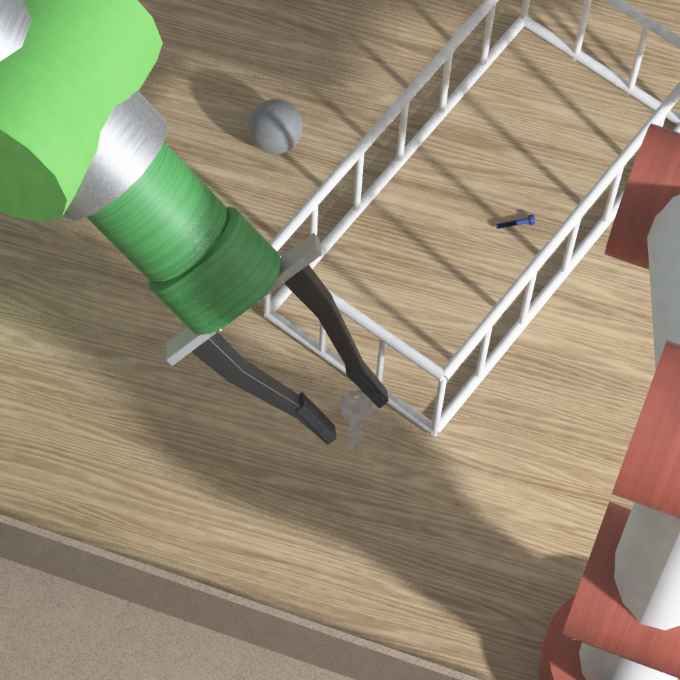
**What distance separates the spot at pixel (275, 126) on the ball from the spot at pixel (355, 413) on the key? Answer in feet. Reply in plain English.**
Roughly 1 foot.

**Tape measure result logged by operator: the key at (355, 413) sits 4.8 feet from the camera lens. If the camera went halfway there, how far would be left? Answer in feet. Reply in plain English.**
That comes to 2.4 feet.

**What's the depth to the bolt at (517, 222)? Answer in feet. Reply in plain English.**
That's 5.6 feet.

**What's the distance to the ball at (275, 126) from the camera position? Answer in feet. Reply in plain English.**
That's 5.6 feet.

